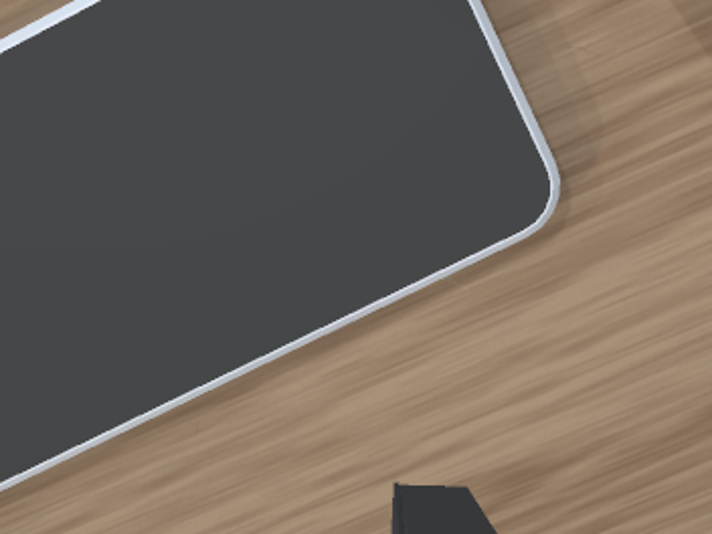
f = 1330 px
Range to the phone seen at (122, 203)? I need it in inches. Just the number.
9.2
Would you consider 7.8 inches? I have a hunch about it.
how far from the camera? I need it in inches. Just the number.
9.2
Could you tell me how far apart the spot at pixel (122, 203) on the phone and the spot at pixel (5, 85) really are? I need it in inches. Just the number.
1.1
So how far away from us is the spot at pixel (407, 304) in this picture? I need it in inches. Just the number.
9.9
